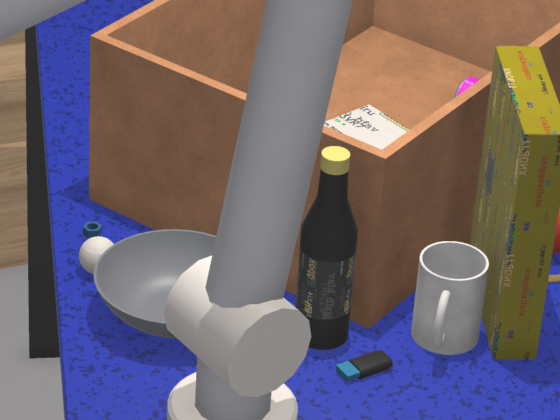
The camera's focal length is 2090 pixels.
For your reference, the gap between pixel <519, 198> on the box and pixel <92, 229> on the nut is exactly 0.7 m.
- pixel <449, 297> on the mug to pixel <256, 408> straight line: 0.3 m.
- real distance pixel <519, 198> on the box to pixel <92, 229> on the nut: 0.7 m.
